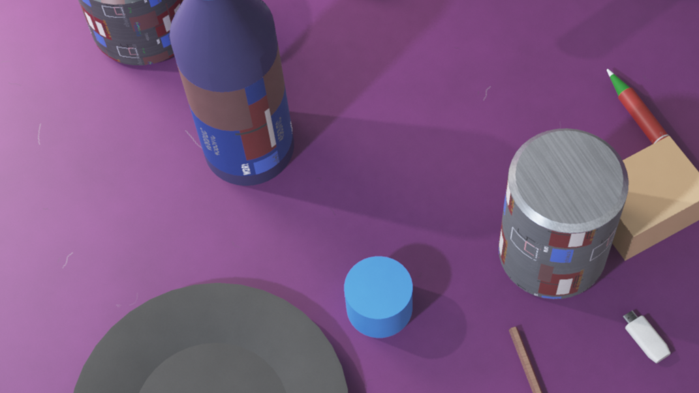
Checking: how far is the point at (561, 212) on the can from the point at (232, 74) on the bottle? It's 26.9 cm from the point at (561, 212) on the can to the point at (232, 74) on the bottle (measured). According to the information above, 26.9 cm.
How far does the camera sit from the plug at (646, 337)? 101.2 cm from the camera.
